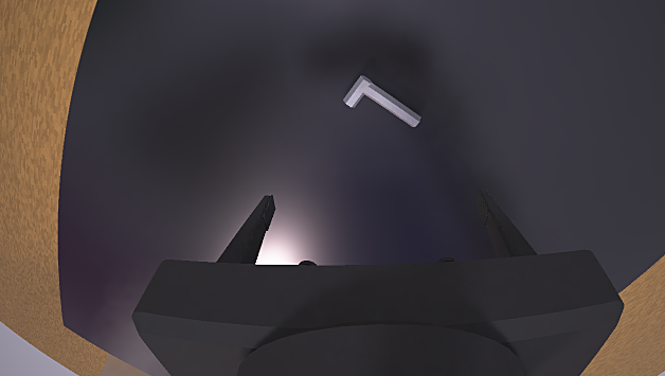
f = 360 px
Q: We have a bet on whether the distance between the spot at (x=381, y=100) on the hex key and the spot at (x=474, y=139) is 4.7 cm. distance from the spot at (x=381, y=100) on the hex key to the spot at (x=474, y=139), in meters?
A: 0.065 metres.
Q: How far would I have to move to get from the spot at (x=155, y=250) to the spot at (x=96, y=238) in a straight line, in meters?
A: 0.07 metres.
